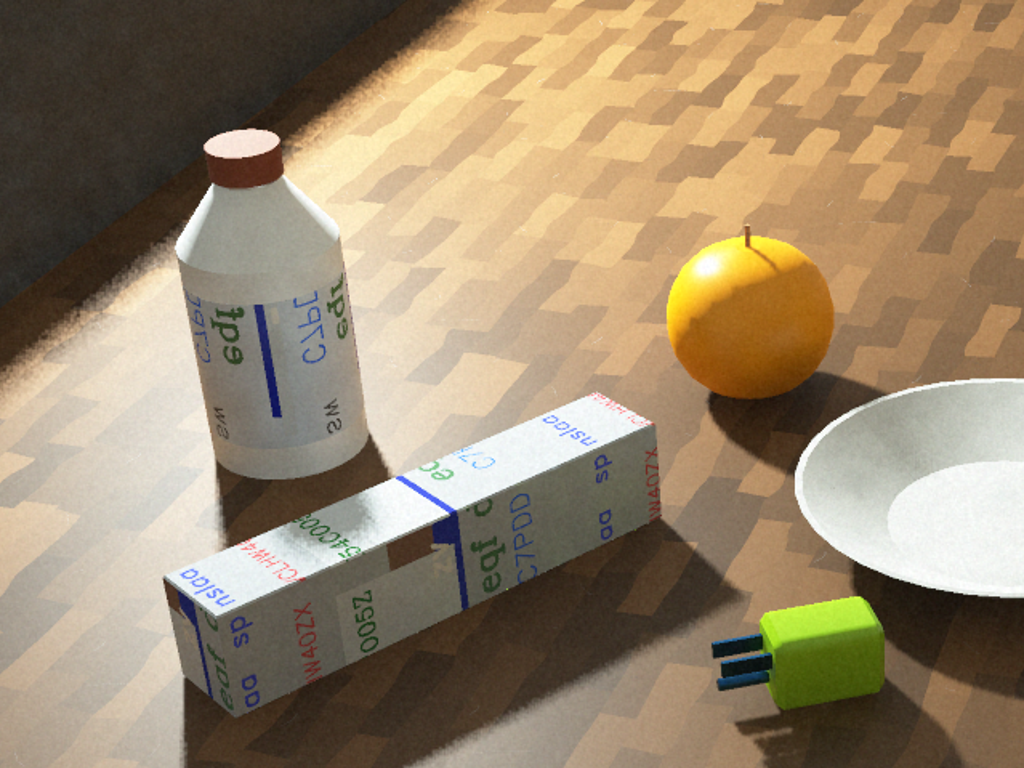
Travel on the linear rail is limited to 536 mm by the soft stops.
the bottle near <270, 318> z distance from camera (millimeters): 916
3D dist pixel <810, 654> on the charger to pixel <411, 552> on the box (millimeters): 159
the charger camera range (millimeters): 798
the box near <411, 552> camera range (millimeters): 839
